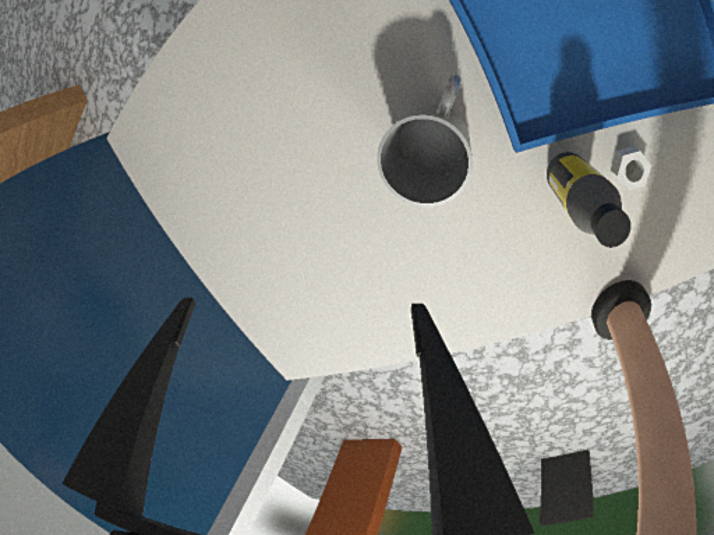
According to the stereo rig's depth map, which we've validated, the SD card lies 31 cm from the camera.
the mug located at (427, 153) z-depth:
31.8 cm
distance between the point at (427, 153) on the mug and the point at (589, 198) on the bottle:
17 cm
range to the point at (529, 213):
32 cm
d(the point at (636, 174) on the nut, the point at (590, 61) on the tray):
12.6 cm
